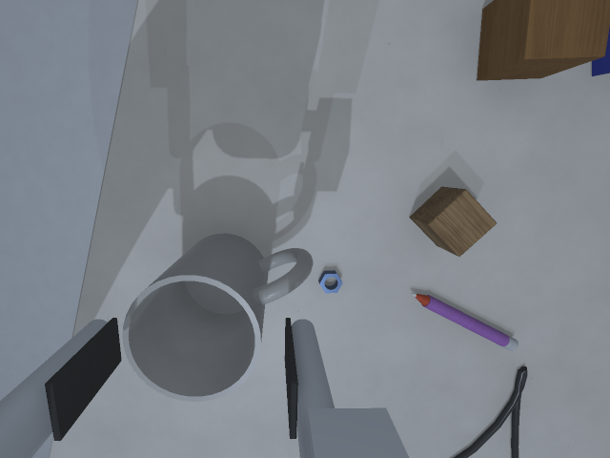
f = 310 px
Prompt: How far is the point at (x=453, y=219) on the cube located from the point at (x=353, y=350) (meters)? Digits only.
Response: 0.135

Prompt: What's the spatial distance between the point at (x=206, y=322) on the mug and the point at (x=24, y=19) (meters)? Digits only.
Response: 1.205

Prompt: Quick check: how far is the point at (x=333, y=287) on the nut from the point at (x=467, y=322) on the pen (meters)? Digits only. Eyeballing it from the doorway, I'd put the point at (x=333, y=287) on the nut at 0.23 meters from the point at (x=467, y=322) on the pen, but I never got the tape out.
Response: 0.111

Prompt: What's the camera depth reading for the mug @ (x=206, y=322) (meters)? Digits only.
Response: 0.232

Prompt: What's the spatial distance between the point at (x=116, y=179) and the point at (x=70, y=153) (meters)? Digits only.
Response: 0.959

